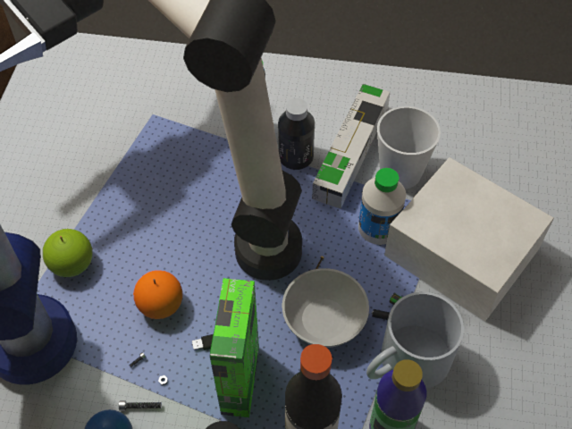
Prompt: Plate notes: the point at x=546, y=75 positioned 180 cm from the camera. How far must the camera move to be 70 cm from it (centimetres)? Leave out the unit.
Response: 110

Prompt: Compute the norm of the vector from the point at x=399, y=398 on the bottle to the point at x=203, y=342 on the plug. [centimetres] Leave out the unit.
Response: 23.8

